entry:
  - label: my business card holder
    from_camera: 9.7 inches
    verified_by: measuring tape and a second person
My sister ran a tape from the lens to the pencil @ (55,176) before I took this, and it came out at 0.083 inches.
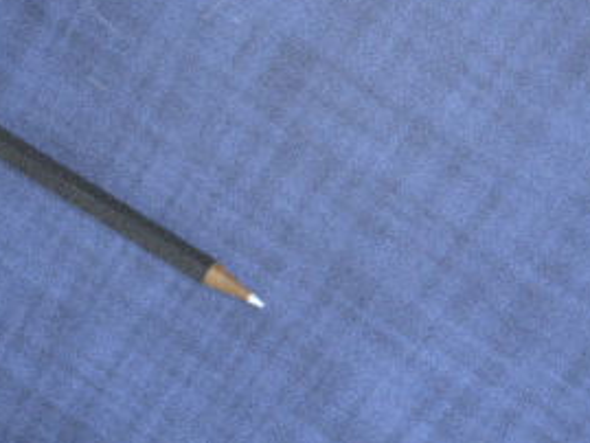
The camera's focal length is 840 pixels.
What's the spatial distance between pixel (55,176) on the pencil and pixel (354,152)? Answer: 3.5 inches
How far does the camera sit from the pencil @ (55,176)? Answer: I think there's been a mix-up: it looks like 10.1 inches, not 0.083 inches.
